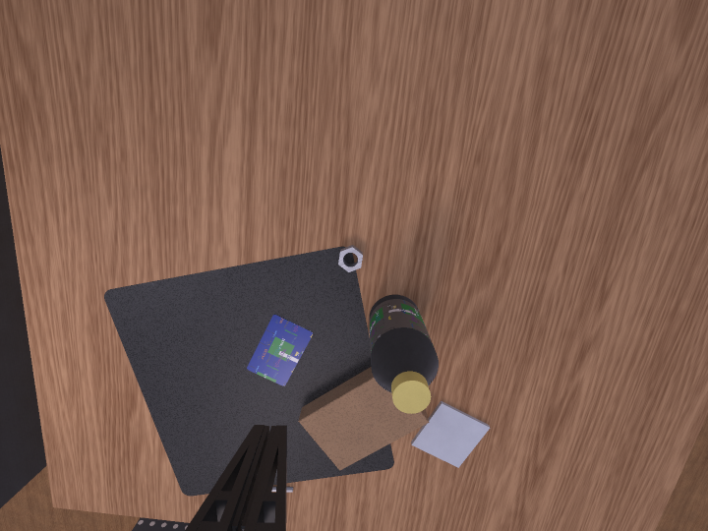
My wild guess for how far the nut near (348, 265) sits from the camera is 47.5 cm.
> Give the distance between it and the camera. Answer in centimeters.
38.8 cm, roughly.
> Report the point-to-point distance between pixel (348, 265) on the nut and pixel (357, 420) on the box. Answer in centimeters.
It comes to 19.2 cm.
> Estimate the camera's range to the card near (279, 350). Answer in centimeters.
Somewhere near 42.9 cm.
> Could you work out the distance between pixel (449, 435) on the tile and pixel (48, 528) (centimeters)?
It's about 234.6 cm.
